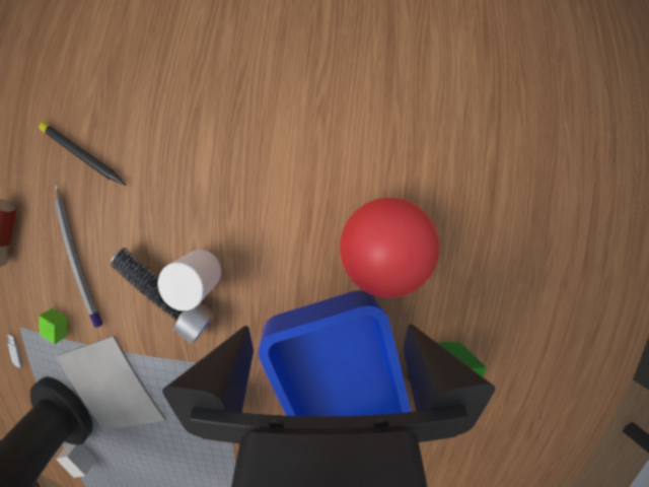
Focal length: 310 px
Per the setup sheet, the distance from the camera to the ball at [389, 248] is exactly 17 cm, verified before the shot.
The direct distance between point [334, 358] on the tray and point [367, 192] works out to 13.6 cm.
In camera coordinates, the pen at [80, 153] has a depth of 19.6 cm.
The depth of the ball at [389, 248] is 17 cm.
